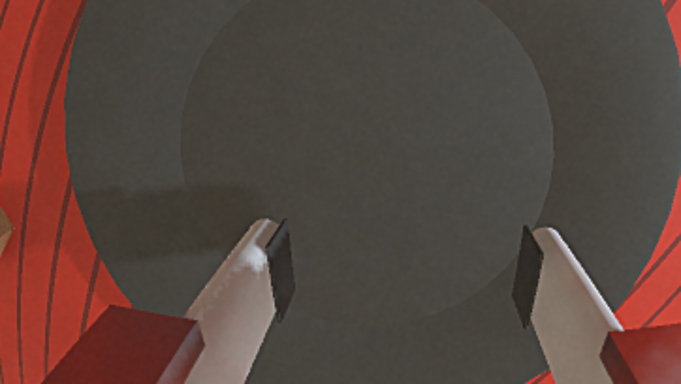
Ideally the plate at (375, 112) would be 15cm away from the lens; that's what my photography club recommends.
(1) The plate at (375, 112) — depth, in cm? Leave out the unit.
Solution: 14
